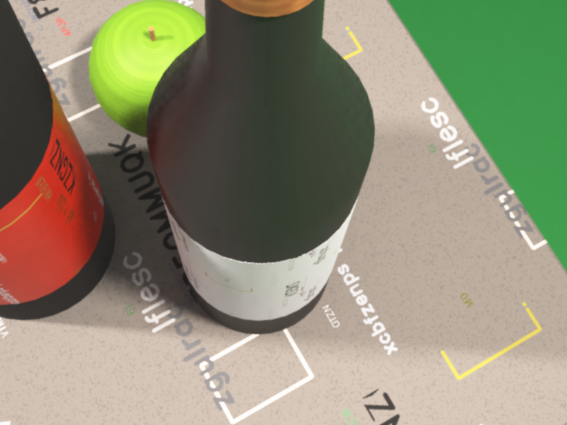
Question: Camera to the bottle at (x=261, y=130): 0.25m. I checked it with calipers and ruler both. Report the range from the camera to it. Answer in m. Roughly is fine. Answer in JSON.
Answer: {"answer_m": 0.25}

